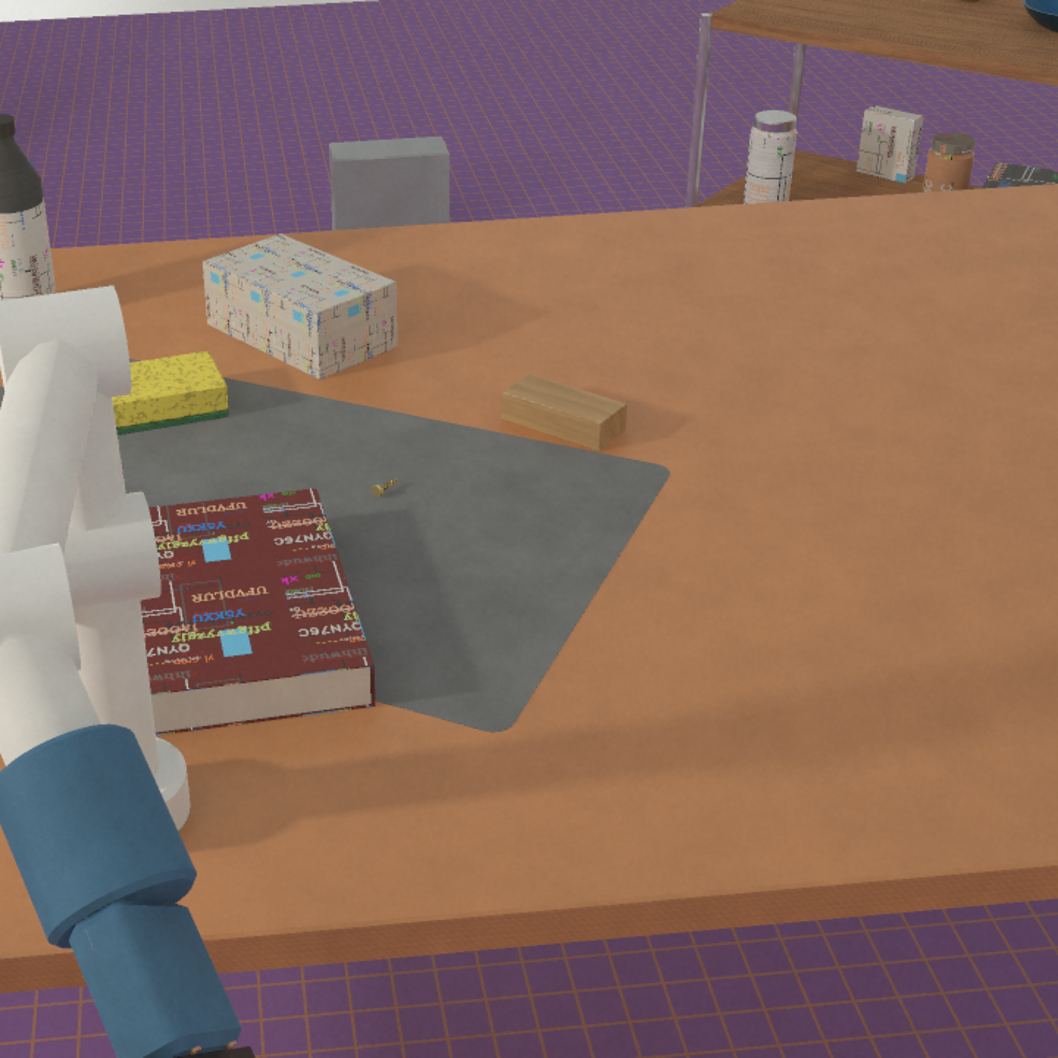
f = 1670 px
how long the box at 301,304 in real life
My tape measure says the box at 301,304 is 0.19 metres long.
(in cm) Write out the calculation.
True span: about 19.0 cm, as given
So the length is 19.0 cm.
